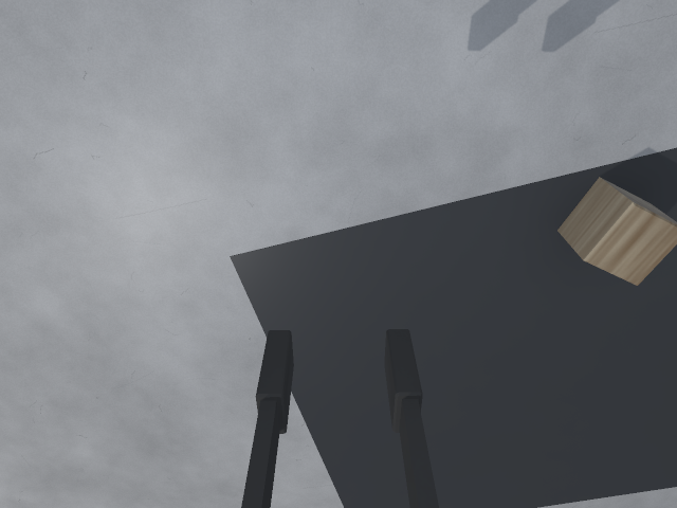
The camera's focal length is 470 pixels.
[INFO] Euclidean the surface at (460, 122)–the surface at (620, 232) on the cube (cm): 8.9
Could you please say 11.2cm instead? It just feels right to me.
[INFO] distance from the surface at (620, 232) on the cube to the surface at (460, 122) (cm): 8.9
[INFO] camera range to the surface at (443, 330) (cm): 28.4
